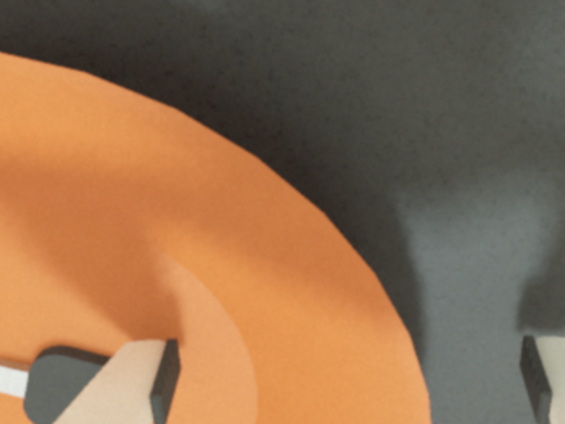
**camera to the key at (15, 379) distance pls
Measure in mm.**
148 mm

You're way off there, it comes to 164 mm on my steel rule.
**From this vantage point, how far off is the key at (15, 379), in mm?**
164 mm

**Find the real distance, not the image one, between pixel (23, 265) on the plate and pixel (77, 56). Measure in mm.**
44 mm

